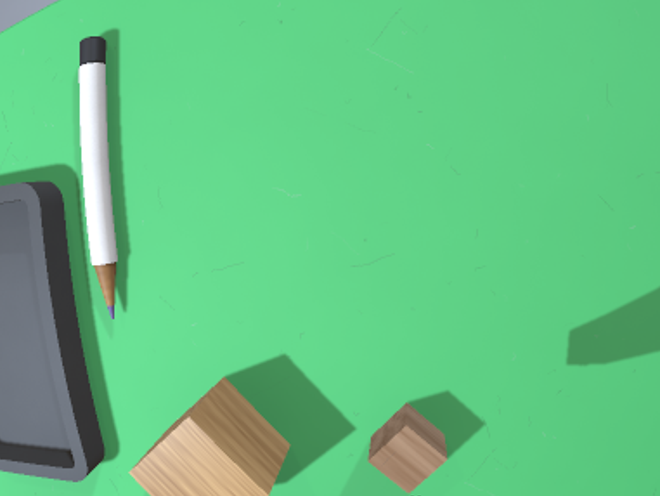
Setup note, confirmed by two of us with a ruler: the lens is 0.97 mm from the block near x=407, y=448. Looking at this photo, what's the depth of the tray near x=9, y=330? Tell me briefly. 215 mm from the camera.
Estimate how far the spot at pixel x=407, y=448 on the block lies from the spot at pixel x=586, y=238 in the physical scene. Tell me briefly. Roughly 98 mm.
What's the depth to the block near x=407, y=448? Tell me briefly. Roughly 177 mm. The 0.97 mm figure must have the wrong number or unit.
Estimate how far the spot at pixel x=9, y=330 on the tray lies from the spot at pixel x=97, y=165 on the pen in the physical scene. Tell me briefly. roughly 90 mm
